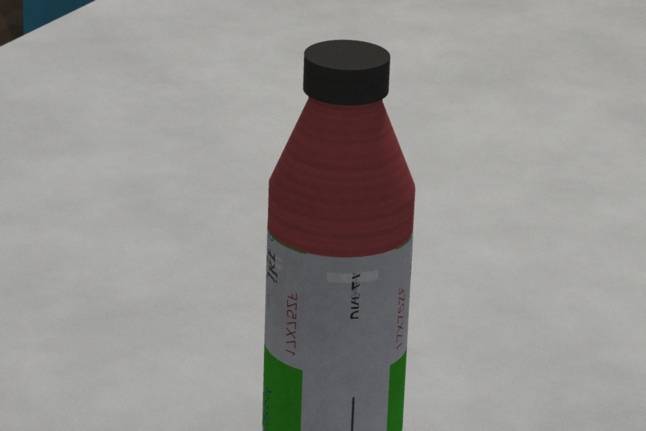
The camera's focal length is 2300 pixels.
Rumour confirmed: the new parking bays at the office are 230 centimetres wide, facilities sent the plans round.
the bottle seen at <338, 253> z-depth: 80.1 centimetres
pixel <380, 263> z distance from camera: 80.7 centimetres
